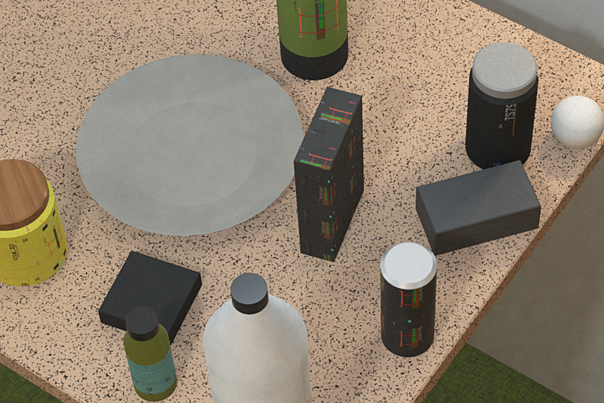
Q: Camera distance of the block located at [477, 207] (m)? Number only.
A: 1.77
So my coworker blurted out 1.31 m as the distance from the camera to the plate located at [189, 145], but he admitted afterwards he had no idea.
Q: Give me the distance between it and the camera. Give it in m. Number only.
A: 1.88
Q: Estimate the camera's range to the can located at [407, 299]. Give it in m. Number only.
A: 1.62
